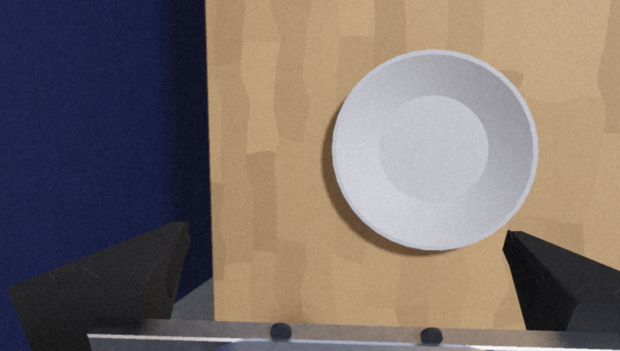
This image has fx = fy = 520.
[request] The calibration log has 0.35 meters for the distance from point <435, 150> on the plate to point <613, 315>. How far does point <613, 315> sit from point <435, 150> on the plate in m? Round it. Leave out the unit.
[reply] 0.35
